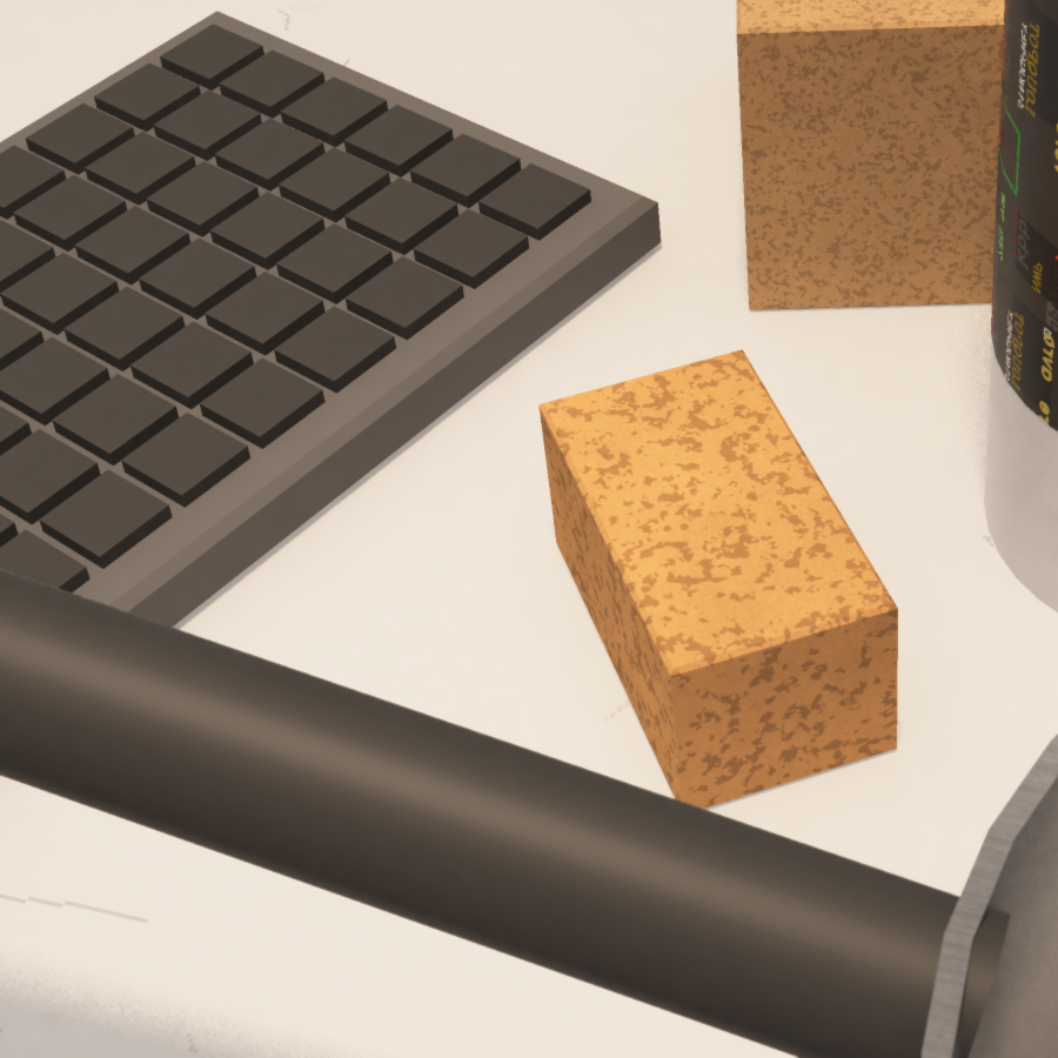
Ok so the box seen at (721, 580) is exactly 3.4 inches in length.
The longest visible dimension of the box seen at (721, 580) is 3.4 inches.
